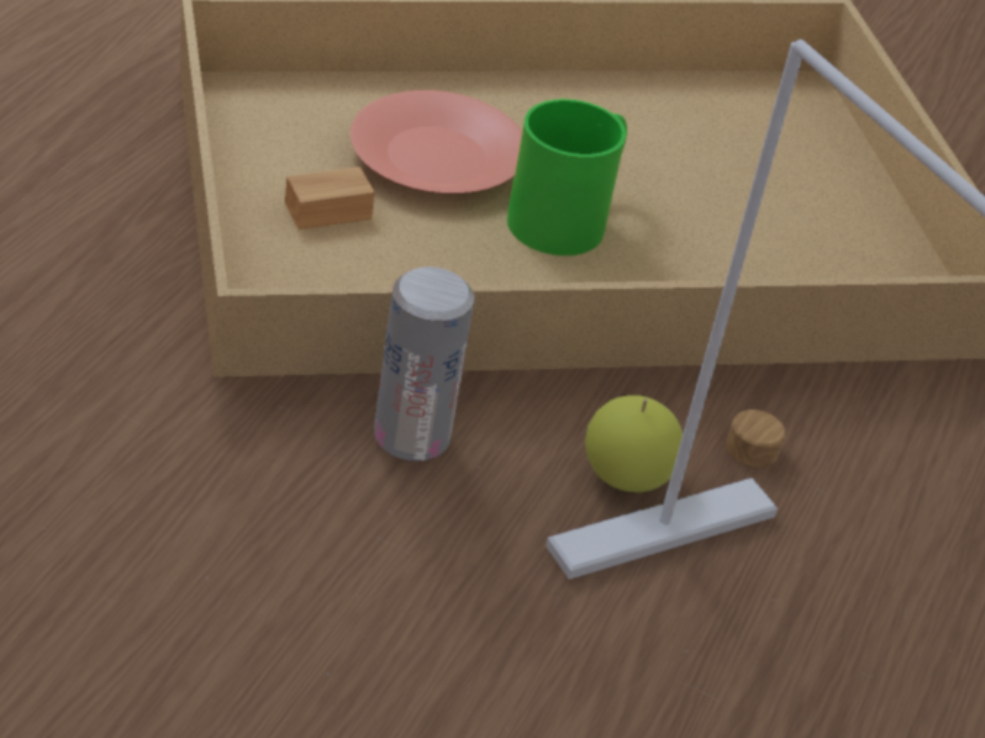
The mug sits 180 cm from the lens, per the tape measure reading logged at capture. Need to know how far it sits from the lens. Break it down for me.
Depth = 180.0 cm (from the question)
So the depth is 180.0 cm.
